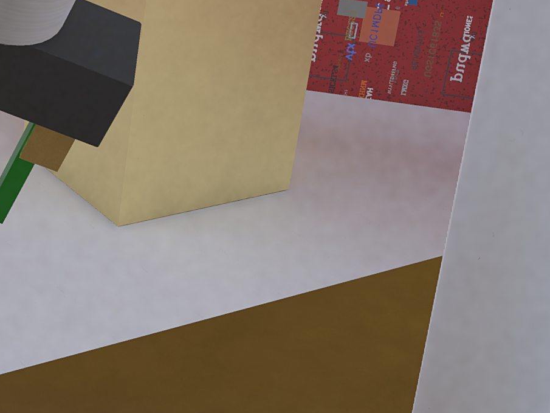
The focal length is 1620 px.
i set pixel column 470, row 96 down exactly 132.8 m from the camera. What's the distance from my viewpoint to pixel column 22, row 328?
93.6 in.
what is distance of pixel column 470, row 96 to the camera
About 132.8 in, going by the photo. Is 132.8 m a typo?
